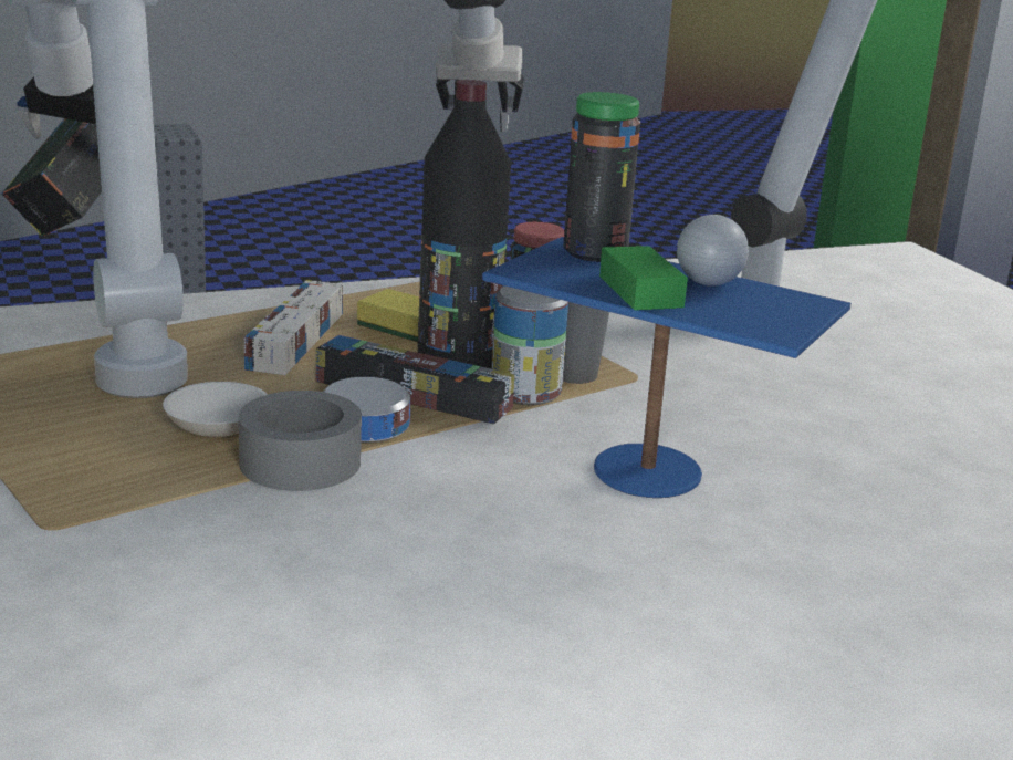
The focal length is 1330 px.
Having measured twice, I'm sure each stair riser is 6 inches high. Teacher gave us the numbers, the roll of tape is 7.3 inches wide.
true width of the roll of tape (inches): 7.3
